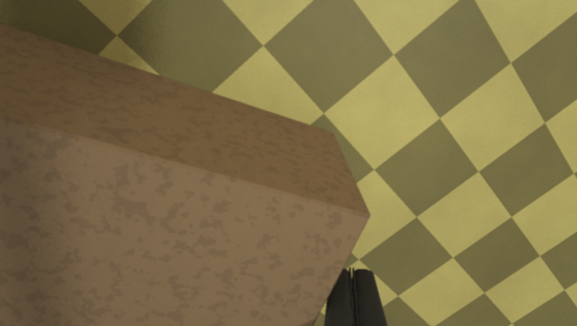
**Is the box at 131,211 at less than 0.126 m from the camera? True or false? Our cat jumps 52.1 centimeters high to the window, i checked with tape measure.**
true

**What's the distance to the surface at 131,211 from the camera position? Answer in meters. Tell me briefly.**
0.103 m, roughly.

